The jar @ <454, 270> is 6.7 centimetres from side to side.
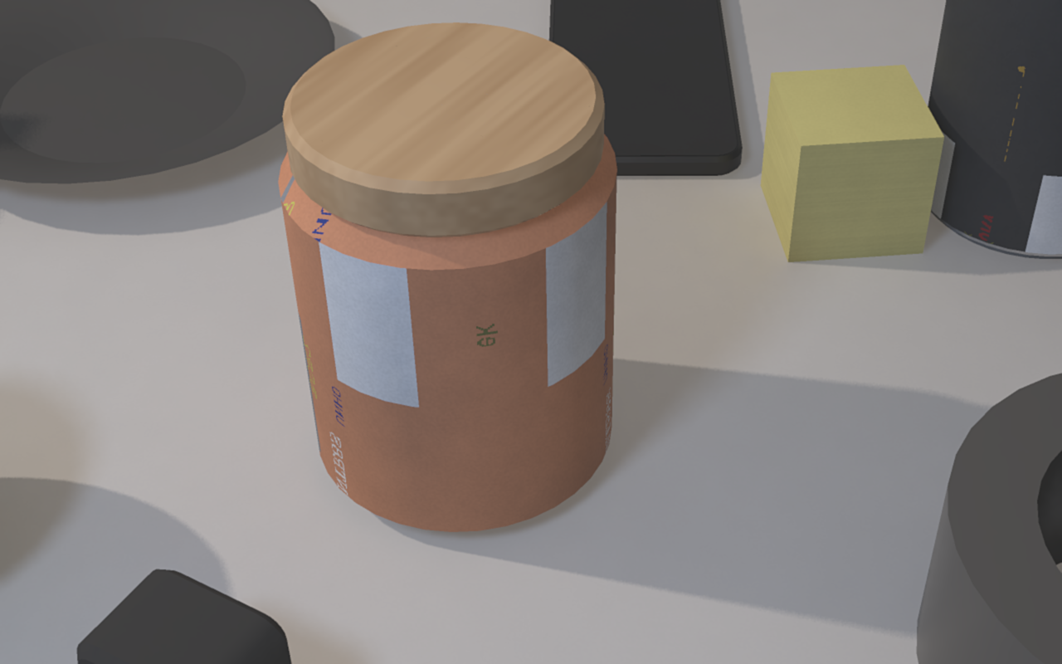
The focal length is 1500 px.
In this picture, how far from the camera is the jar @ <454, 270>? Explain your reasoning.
Real size = 6.7 cm, as given
Edges: (296, 301), (615, 252)
Size in pixels = √((615 - 296)² + (301 - 252)²) = 323 px
Distance from the camera = focal length × real size / size in pixels = 1500 × 6.7 / 323 = 31.1 cm
